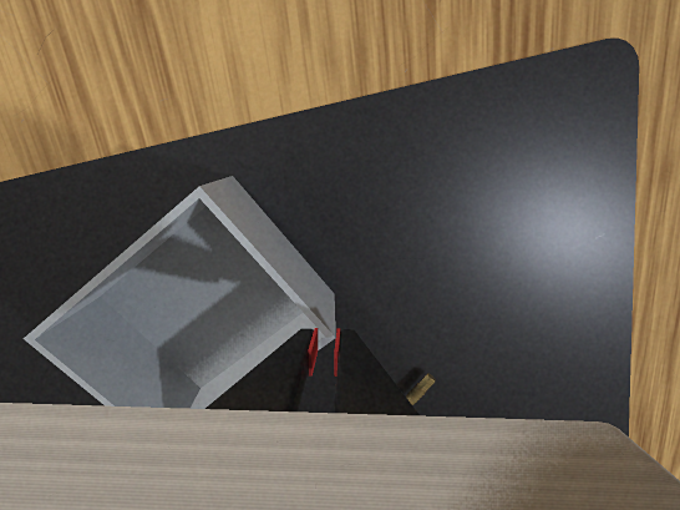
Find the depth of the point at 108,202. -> 201 millimetres
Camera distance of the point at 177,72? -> 184 millimetres
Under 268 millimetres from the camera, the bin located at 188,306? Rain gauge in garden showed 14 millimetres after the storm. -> yep
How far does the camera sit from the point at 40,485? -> 44 millimetres
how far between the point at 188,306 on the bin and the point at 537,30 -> 247 millimetres
